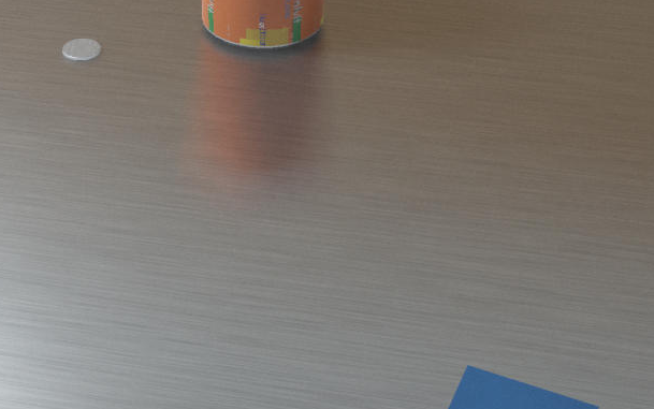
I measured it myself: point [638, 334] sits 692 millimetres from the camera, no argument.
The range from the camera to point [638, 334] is 692 millimetres.
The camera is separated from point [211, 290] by 704 millimetres.
